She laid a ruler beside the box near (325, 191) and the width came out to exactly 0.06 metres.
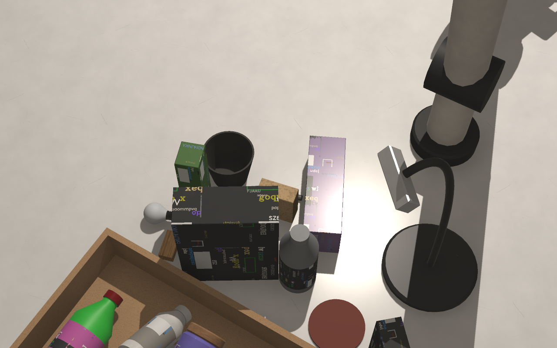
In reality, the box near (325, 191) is 0.06 metres wide.
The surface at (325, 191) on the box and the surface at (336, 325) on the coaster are 0.21 metres apart.
